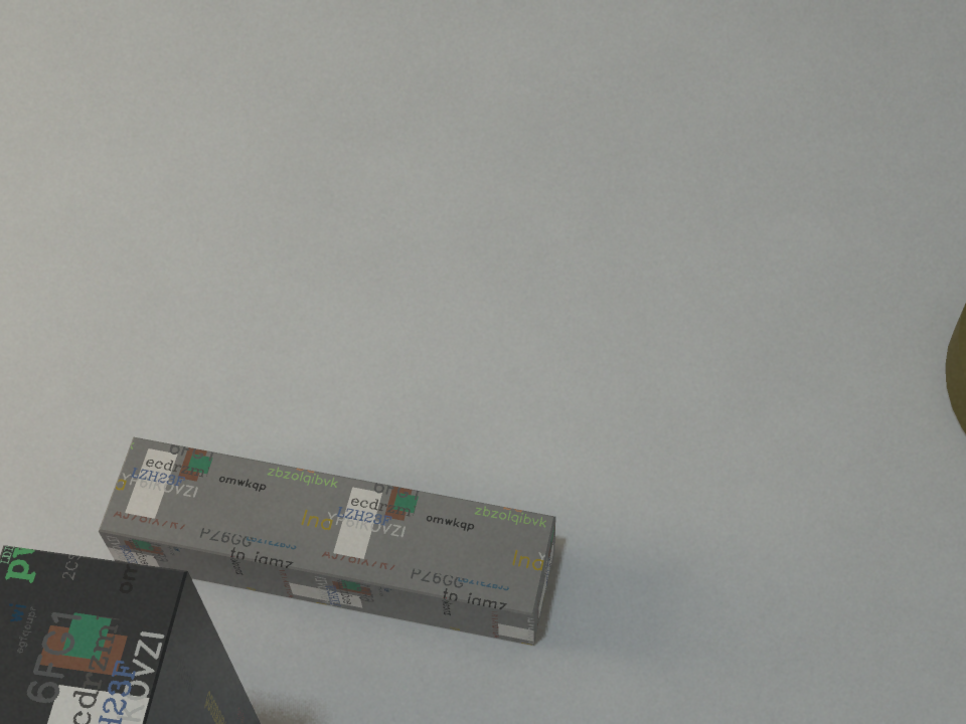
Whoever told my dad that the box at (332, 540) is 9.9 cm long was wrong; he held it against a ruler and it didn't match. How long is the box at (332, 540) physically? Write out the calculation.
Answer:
Distance ≈ 67.3 cm
Edges: (112, 496), (548, 581)
Apparent size = sqrt((548 - 112)^2 + (581 - 496)^2) = 444 px
Focal length ≈ 1640 px
True size = distance * apparent size / focal length = 67.3 * 444 / 1640 = 18.2 cm
